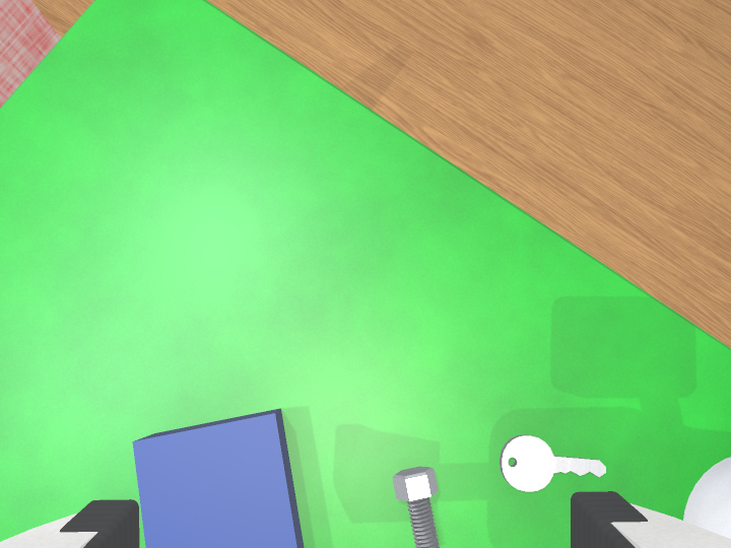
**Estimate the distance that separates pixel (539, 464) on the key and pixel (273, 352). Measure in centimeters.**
12.5

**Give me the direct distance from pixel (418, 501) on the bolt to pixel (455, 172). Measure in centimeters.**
14.7

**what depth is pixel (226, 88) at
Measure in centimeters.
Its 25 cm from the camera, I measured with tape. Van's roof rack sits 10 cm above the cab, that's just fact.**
25

